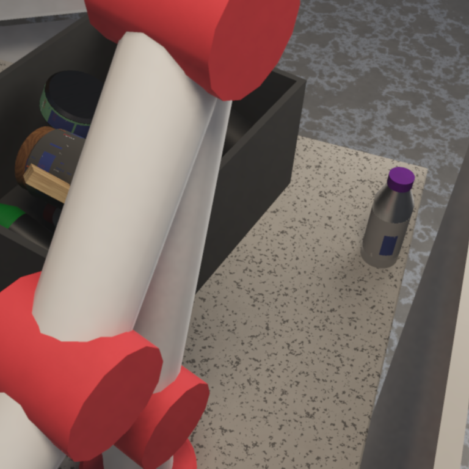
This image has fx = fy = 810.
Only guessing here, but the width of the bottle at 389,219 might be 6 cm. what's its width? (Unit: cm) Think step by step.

Depth: about 96.3 cm
Edge pixels: (370, 211), (408, 223)
Size in pixels = sqrt((408 - 370)^2 + (223 - 211)^2) = 40 px
Real size = depth * size in pixels / focal length = 96.3 * 40 / 810 = 4.8 cm
